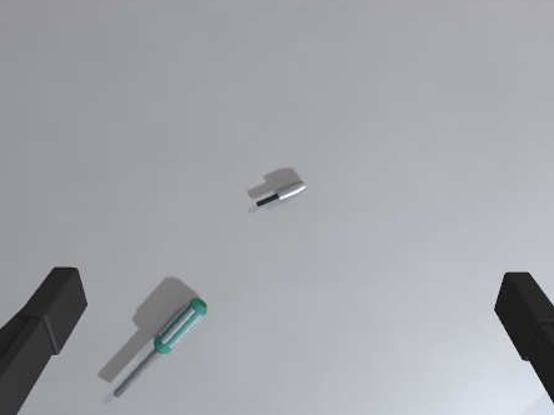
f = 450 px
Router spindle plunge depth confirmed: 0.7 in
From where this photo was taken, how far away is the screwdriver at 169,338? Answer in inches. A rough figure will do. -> 14 in.
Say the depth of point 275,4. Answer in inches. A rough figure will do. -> 13 in.
